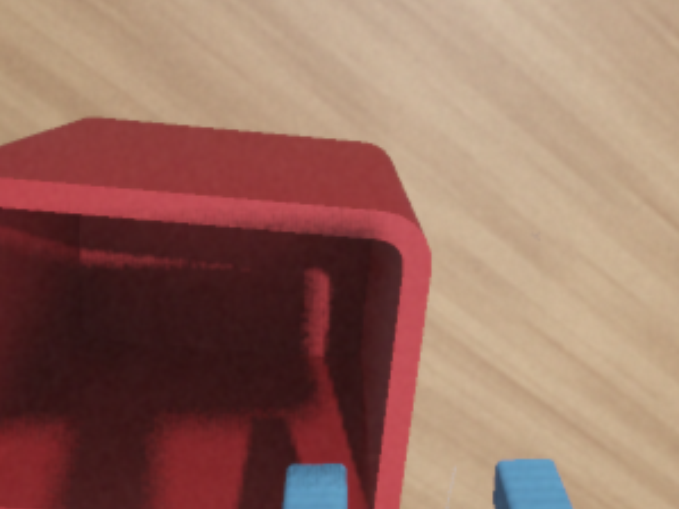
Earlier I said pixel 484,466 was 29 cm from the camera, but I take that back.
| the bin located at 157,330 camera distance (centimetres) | 22 |
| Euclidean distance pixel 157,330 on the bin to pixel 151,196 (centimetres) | 10 |
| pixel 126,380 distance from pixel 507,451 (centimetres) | 12 |
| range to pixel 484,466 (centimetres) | 23 |
